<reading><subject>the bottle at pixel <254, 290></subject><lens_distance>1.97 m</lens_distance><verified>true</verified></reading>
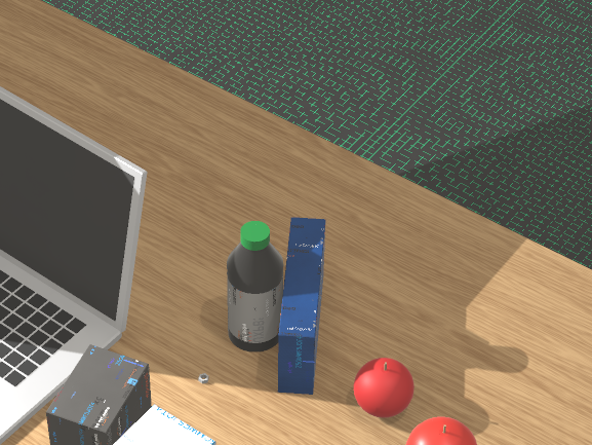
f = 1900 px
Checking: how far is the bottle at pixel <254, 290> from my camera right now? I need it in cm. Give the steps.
Distance from the camera ≈ 197.0 cm (your figure)
Answer: 197.0 cm
